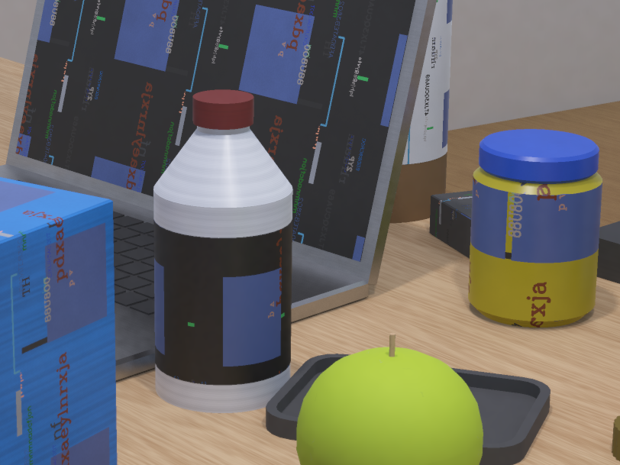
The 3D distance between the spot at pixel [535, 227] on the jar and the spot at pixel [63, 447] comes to 430 millimeters.
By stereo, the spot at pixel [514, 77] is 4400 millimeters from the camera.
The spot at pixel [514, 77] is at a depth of 4400 millimeters.
